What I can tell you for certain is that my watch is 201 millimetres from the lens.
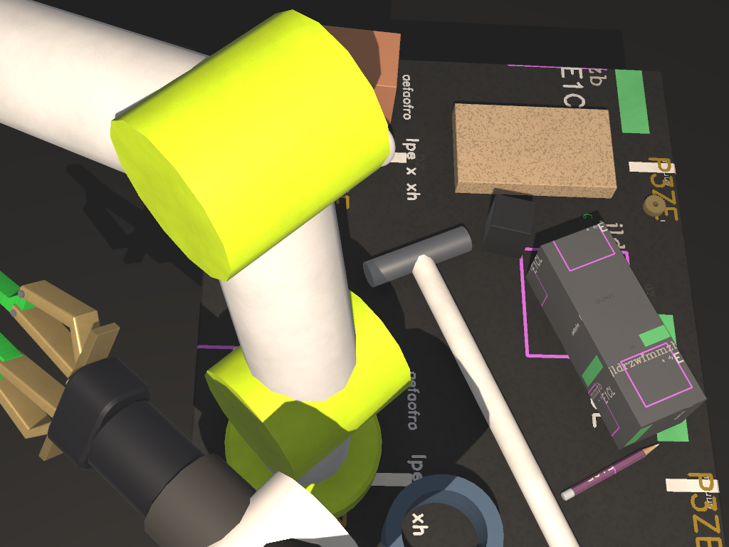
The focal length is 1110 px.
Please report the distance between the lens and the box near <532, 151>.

Estimated at 1178 millimetres.

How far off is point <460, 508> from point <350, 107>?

525 millimetres

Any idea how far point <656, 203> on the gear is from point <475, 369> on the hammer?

The distance is about 288 millimetres.

